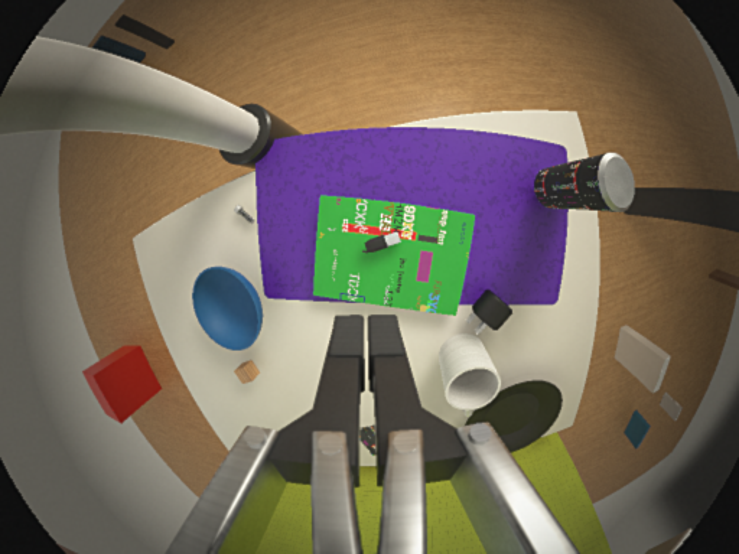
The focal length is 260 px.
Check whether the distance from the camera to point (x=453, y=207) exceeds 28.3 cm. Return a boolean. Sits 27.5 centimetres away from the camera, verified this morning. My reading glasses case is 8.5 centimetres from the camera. false
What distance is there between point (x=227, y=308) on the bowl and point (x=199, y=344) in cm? 12.5 cm
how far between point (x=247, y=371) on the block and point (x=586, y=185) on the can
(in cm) 48.1 cm
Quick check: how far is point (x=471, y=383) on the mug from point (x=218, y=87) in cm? 176.8 cm
